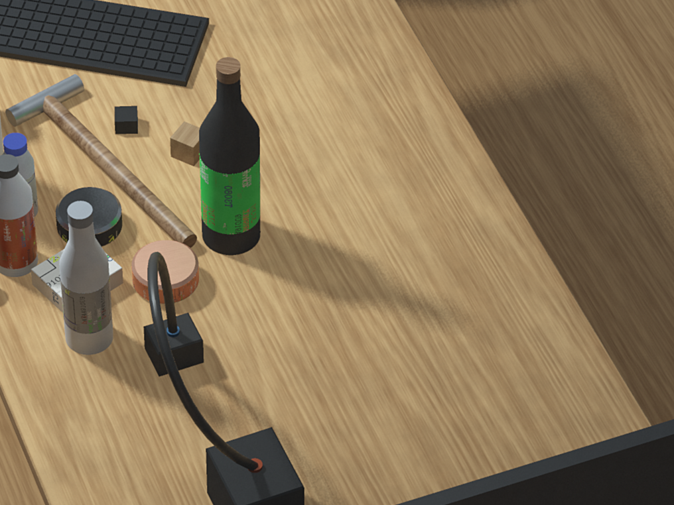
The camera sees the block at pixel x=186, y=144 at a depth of 3.8 meters.
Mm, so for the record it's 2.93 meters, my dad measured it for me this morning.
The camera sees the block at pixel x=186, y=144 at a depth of 2.93 meters.
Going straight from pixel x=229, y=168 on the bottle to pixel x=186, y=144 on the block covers 0.17 meters.
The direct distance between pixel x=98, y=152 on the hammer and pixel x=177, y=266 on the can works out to 0.18 meters.
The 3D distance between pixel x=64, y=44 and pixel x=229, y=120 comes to 0.37 meters.
